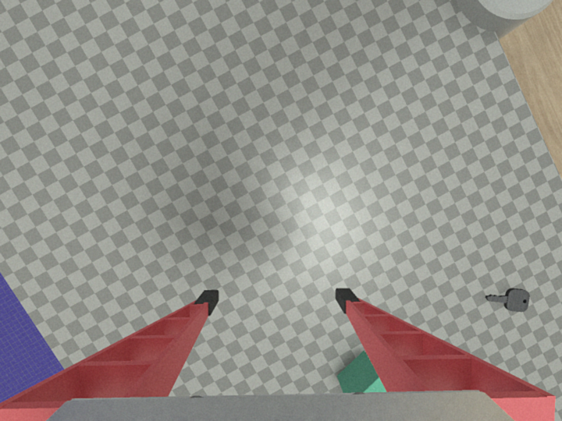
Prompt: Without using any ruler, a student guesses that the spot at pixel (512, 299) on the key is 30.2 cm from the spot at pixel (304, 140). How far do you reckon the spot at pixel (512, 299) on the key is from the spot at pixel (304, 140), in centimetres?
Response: 26.4 centimetres

